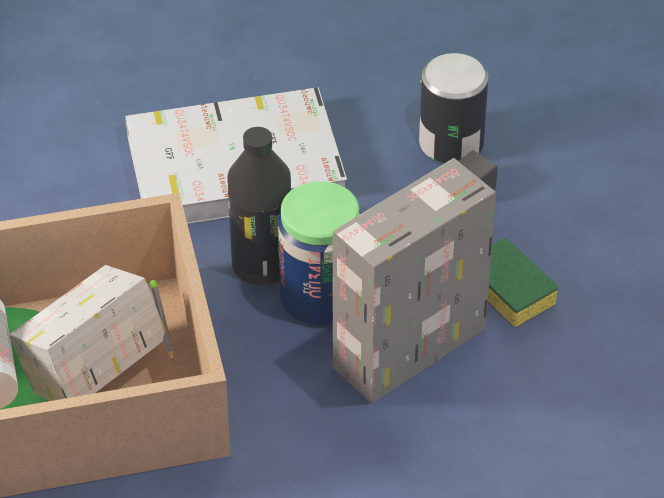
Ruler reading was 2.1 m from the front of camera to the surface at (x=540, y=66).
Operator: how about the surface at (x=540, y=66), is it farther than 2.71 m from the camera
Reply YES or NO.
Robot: NO.
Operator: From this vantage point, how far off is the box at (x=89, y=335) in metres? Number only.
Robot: 1.76
